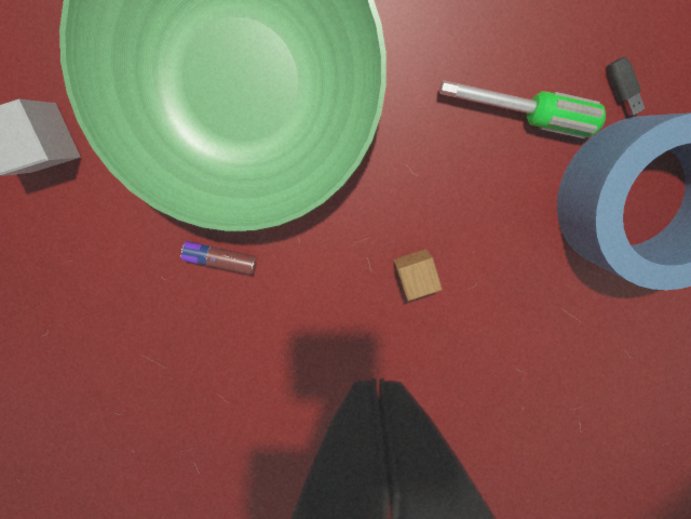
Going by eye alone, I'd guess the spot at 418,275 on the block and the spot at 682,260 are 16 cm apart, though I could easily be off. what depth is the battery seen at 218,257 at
around 30 cm

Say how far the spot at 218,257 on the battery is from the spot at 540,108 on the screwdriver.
around 23 cm

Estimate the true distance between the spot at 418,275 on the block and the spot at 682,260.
around 17 cm

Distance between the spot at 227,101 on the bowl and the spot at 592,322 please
around 32 cm

